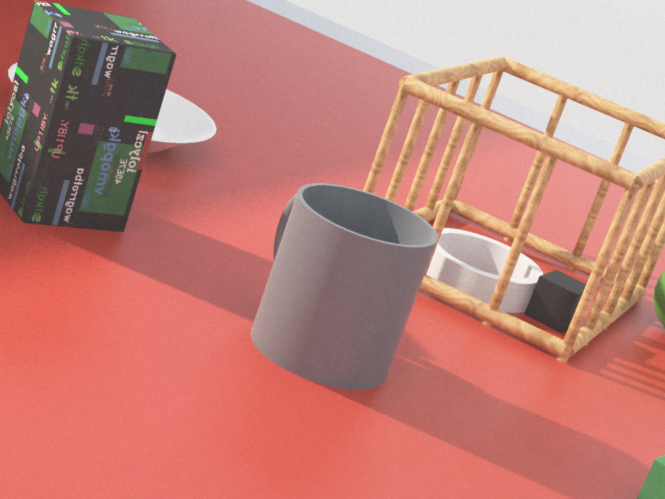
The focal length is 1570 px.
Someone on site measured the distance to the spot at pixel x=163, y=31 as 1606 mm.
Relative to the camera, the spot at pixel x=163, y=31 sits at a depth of 1606 mm.
